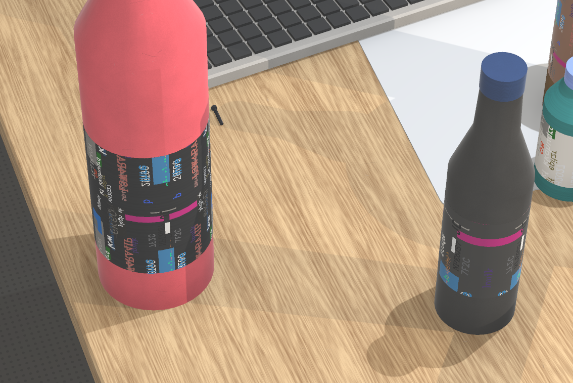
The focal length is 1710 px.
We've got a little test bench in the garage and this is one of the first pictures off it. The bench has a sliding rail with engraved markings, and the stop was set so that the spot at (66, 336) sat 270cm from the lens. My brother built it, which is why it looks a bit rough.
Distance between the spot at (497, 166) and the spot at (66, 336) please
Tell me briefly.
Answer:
From the spot at (497, 166) to the spot at (66, 336) it is 140.2cm.
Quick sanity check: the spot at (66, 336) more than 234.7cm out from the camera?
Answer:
Yes.
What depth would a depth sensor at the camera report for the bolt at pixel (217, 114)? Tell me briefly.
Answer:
The range from the camera to the bolt at pixel (217, 114) is 176.2cm.
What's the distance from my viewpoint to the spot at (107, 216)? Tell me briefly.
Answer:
The depth of the spot at (107, 216) is 150.8cm.
